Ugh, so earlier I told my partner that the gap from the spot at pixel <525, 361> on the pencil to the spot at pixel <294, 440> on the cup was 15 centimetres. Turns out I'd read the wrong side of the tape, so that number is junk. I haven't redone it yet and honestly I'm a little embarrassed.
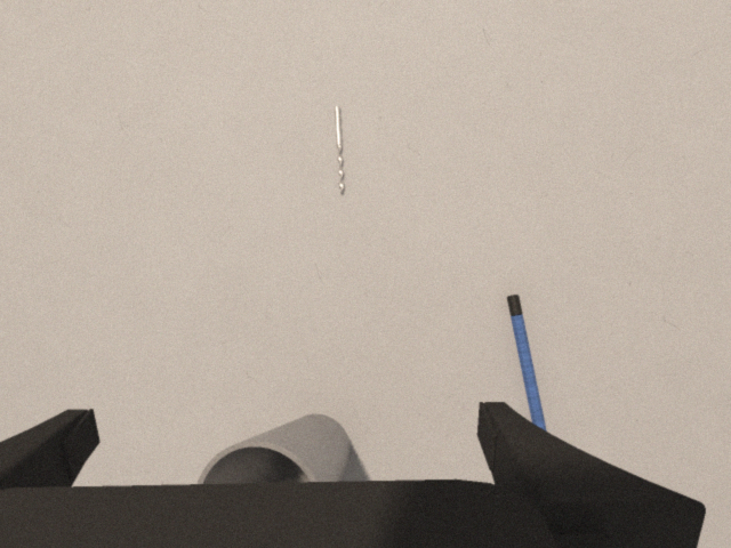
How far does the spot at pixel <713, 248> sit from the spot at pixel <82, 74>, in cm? 48.8 centimetres
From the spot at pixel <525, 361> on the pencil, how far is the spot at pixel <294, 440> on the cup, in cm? 16 centimetres
